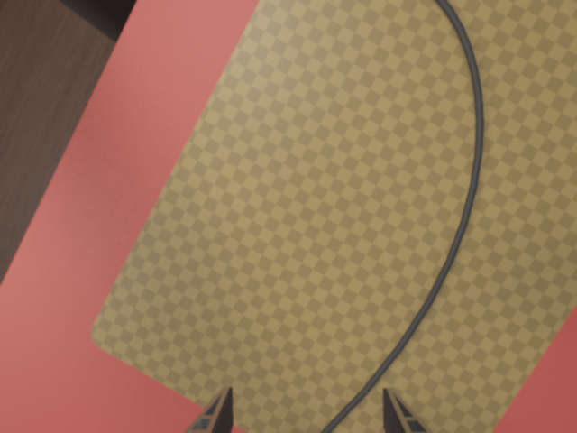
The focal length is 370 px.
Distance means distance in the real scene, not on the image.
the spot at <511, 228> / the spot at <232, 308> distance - 20.8 centimeters.
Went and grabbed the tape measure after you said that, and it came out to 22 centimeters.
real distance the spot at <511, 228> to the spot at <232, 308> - 22 centimeters.
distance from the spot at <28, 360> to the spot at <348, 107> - 33 centimeters.
